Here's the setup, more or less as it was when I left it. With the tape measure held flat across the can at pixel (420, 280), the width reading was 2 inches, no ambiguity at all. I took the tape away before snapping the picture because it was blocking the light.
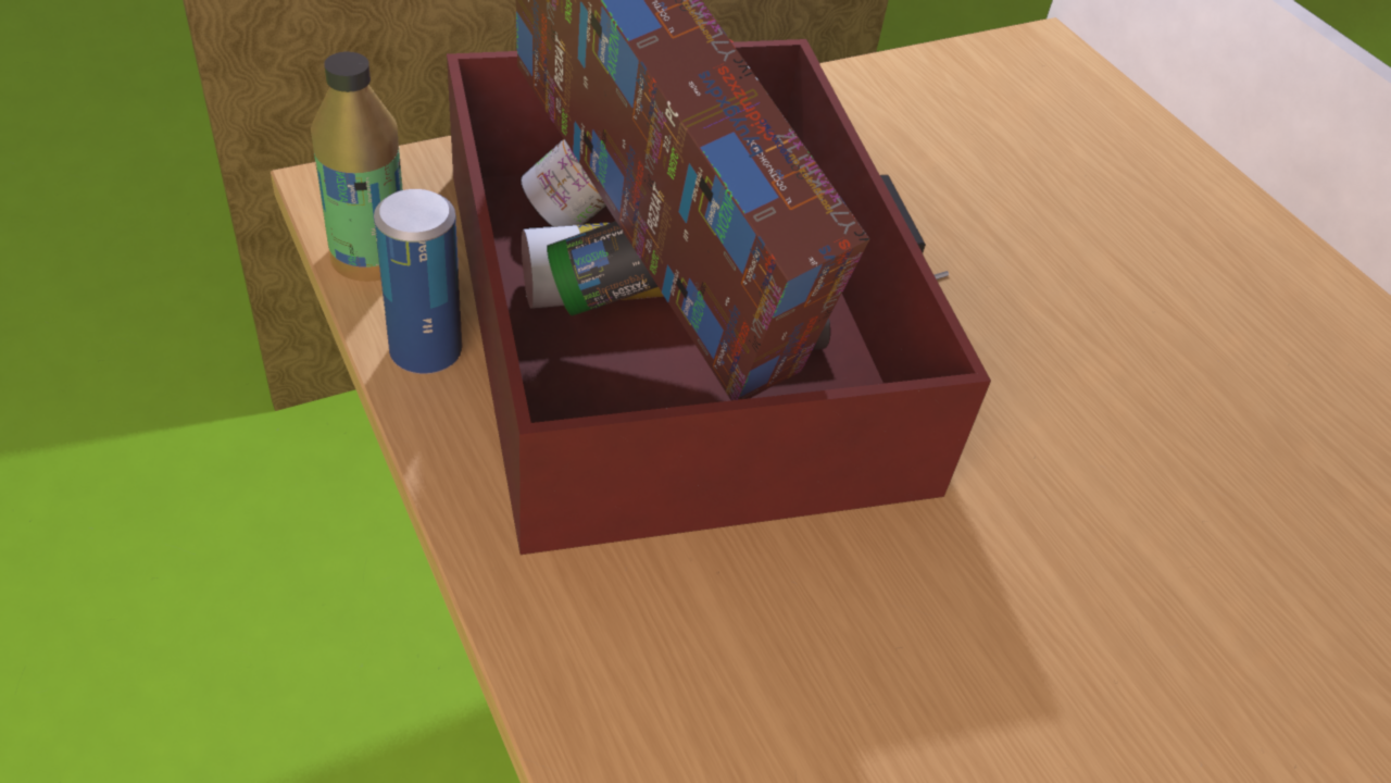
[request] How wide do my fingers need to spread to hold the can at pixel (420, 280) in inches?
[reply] 2 inches.
